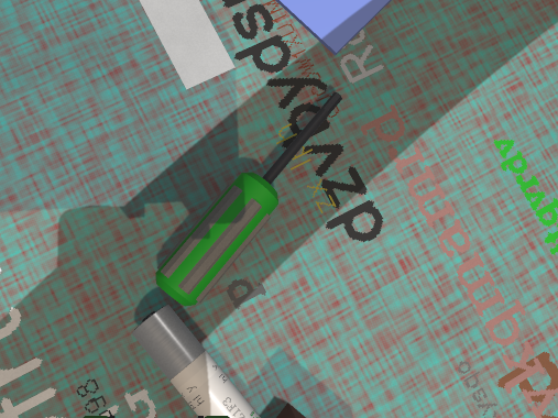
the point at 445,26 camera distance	275 mm
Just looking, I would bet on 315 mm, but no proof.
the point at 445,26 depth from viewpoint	275 mm
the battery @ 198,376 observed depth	221 mm
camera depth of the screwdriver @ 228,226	229 mm
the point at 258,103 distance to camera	262 mm
